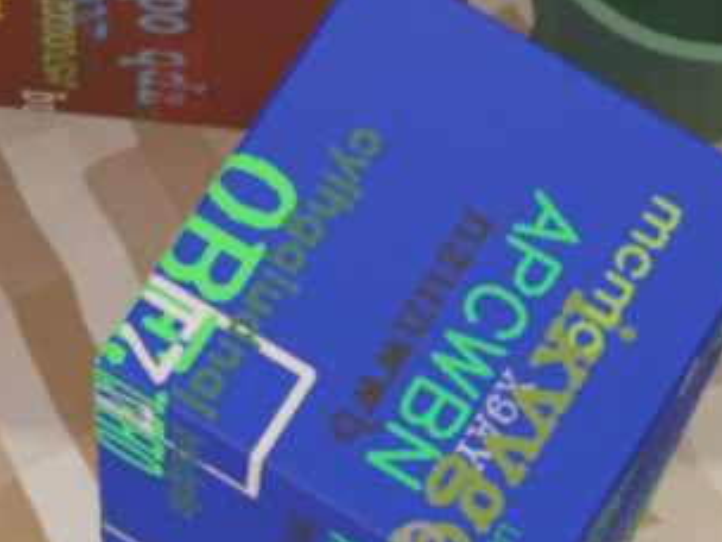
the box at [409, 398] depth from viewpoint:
552 millimeters
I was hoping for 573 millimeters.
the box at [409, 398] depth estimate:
552 millimeters
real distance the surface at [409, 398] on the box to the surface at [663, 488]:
208 millimeters
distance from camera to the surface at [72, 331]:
757 millimeters
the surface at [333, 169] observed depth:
562 millimeters
